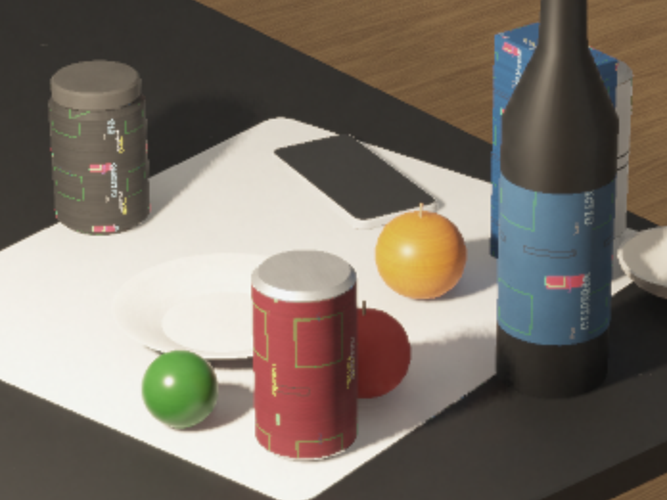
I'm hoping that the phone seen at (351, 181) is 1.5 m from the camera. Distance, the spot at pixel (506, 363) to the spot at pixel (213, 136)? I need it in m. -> 0.5 m.
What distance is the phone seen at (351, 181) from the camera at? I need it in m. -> 1.9 m.
